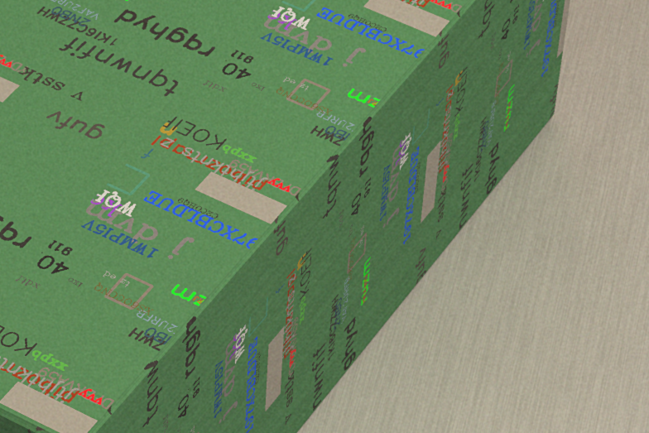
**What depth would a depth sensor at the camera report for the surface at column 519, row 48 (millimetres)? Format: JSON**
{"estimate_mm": 587}

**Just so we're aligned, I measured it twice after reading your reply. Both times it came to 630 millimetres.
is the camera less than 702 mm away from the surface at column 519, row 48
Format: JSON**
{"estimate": true}

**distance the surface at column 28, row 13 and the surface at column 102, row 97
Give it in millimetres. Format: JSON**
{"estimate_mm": 29}

